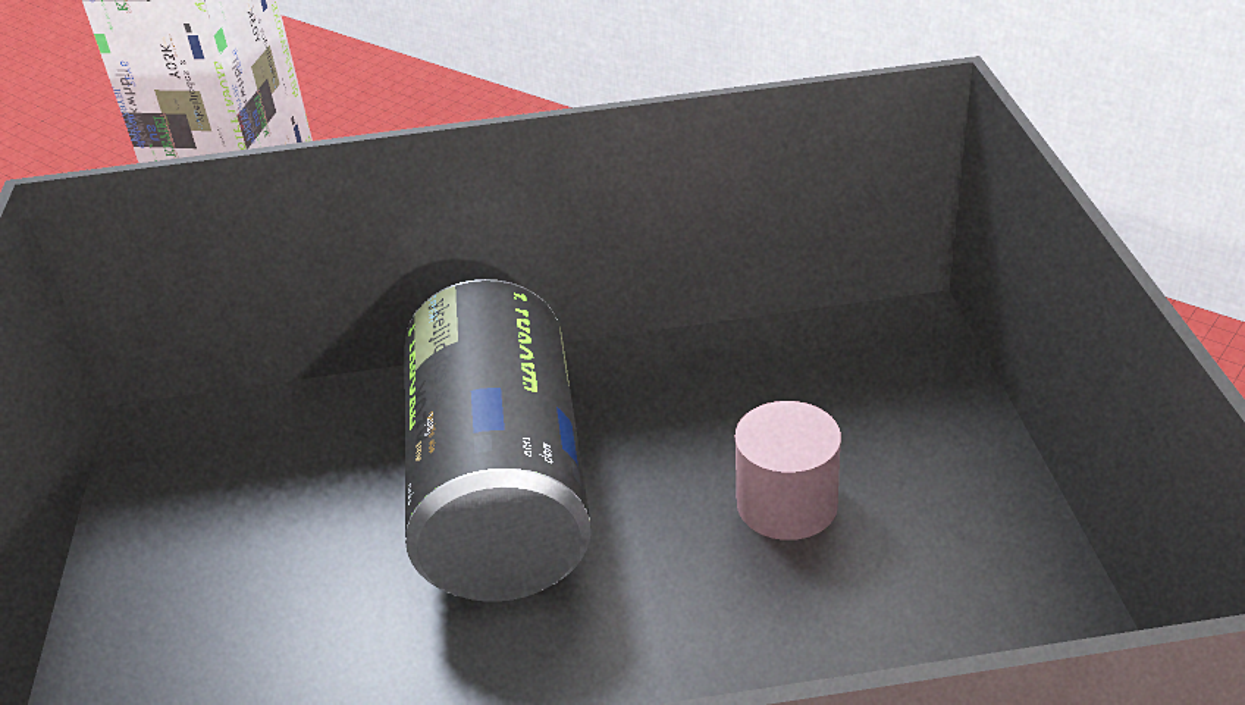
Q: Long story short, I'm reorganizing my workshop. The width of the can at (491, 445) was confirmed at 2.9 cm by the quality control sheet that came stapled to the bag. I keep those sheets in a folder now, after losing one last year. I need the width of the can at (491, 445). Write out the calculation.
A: Physical span = 2.9 cm (as stated)
So the width is 2.9 cm.
